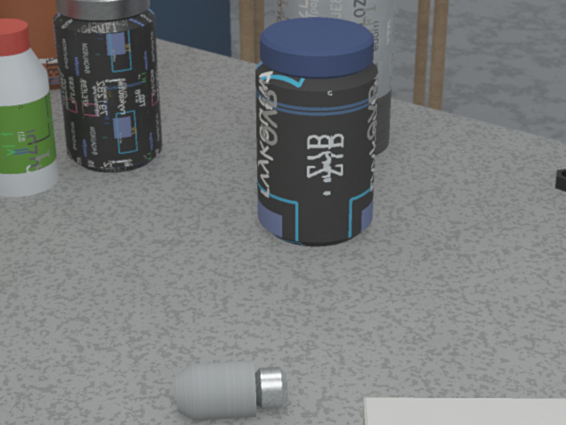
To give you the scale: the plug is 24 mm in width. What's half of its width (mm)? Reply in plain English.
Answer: That would be 12 mm.
